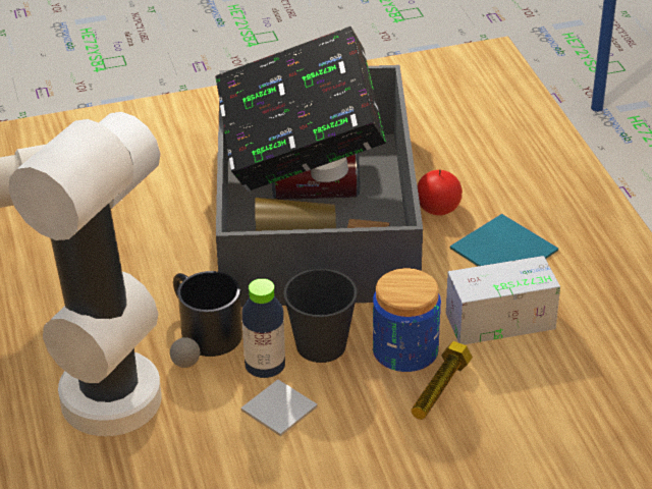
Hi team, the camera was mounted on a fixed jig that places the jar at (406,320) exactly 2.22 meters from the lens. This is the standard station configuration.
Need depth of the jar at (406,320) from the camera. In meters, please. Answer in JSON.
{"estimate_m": 2.22}
